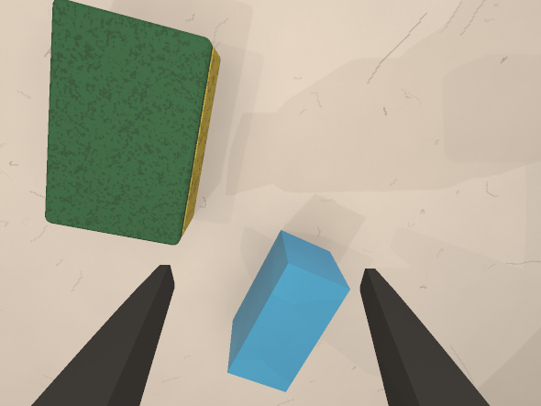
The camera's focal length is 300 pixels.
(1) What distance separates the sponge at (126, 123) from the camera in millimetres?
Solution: 118
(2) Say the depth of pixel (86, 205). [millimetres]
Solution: 127
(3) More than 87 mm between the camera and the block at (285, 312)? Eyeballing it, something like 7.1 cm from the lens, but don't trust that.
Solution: yes
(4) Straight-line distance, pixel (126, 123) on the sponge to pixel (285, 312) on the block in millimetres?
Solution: 107
